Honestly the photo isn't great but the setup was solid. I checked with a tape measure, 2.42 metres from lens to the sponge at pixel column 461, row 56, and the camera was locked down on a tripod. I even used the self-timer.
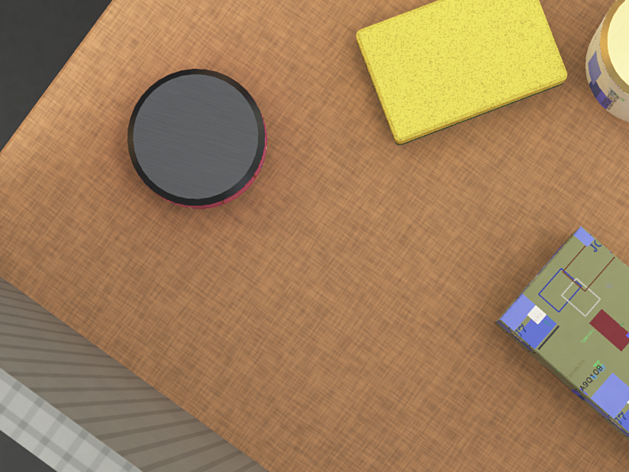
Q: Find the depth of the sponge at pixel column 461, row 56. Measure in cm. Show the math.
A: Distance = 242.0 cm (given)
Answer: 242.0 cm
